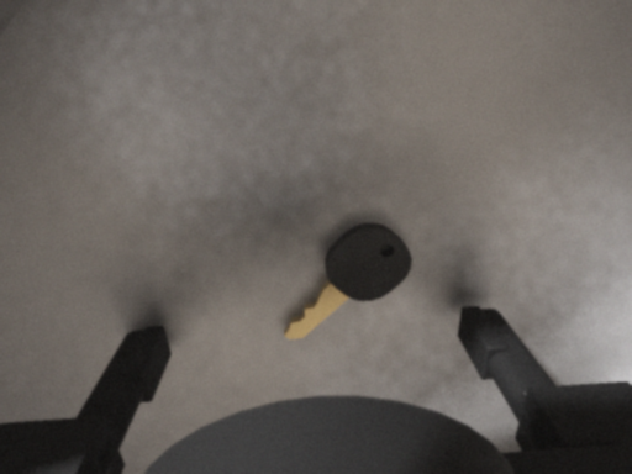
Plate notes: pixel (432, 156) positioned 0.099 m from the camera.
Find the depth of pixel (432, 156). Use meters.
0.099 m
